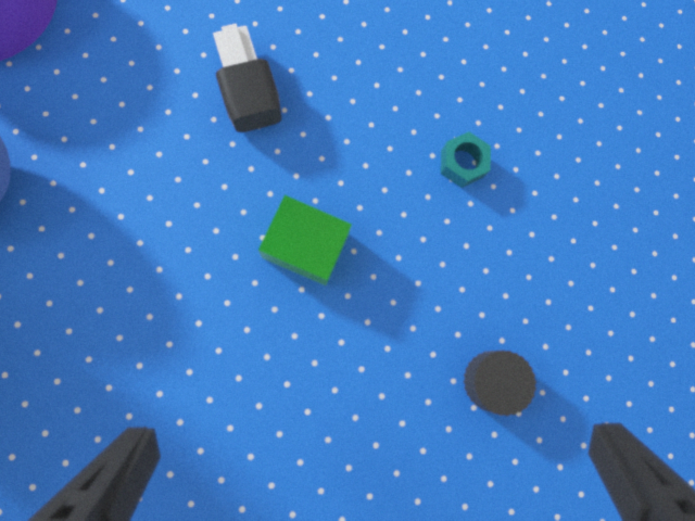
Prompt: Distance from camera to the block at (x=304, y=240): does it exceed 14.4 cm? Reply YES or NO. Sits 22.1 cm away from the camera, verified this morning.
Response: YES

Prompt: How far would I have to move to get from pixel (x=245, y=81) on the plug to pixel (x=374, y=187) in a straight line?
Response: 7.2 cm

